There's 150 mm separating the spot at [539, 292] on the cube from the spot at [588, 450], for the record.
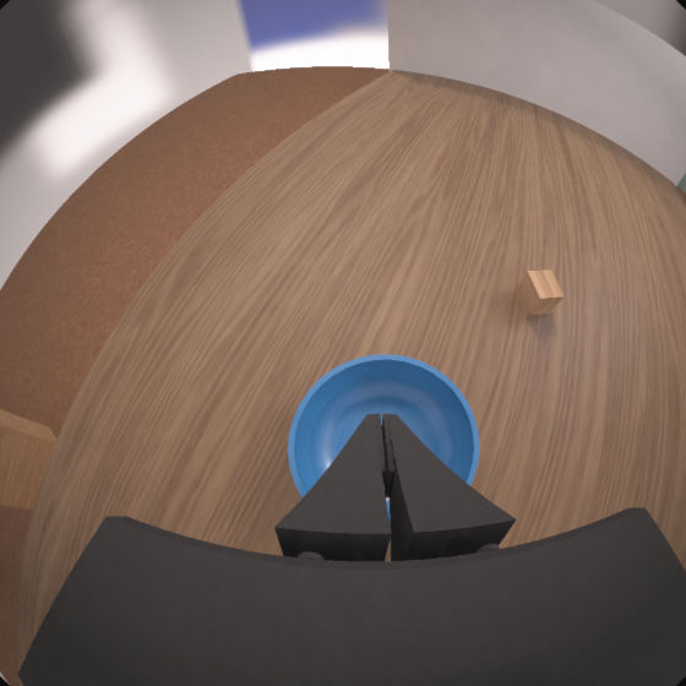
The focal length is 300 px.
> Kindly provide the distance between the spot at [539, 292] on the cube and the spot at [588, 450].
150 mm.
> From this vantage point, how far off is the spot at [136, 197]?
2475 mm.
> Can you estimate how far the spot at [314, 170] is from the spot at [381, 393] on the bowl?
321 mm.
